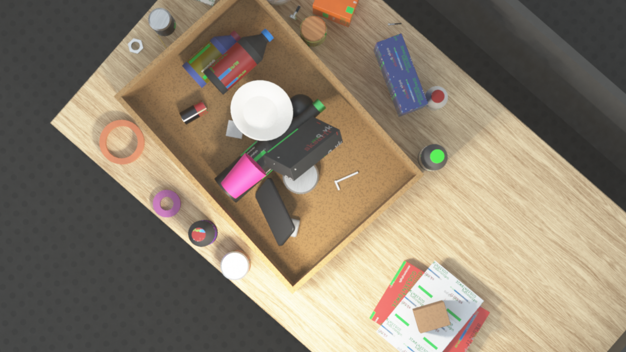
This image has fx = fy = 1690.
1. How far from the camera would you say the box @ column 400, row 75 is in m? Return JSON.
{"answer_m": 3.79}
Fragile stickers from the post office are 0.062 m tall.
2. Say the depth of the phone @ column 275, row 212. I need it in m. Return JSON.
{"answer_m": 3.91}
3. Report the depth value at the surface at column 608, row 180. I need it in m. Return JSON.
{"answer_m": 4.66}
